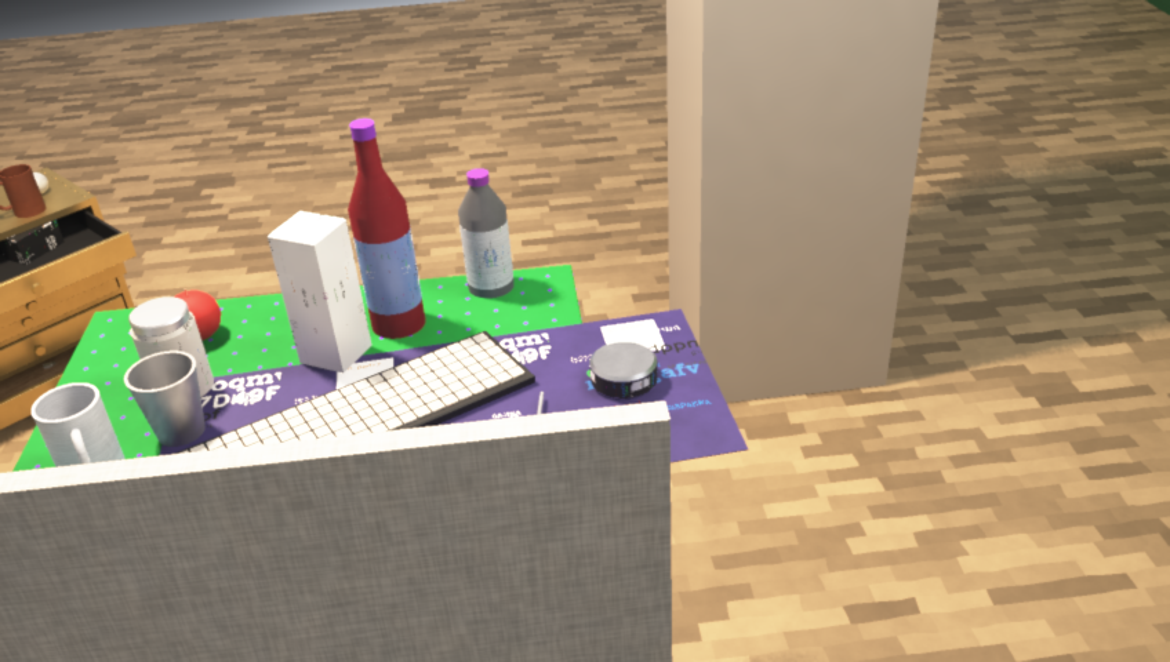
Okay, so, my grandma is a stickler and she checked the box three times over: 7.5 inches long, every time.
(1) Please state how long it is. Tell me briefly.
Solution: 7.5 inches.
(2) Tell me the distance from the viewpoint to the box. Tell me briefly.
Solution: The depth is 45.9 inches.
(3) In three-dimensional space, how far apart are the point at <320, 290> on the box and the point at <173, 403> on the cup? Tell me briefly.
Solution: I get 7.7 inches.
